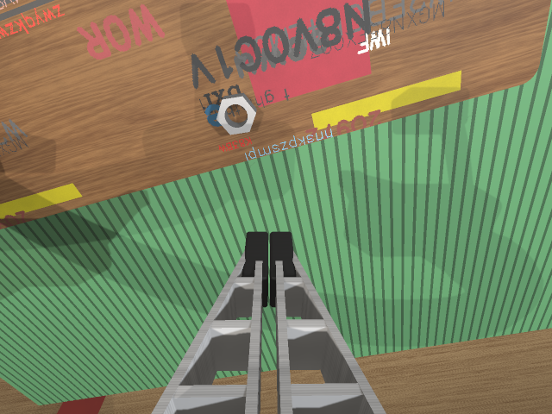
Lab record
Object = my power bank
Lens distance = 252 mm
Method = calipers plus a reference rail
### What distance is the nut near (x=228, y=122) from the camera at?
215 mm

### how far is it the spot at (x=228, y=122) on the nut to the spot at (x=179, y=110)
40 mm

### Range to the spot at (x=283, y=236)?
96 mm

